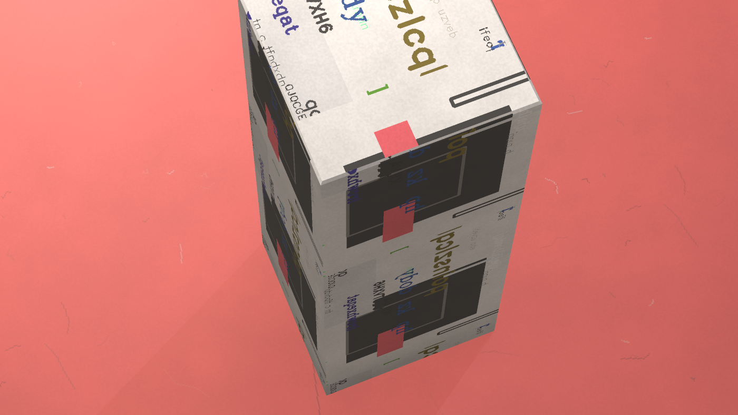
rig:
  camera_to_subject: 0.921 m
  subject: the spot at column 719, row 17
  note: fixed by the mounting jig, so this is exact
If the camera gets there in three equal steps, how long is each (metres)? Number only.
0.307
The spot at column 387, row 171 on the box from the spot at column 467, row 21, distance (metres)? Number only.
0.057
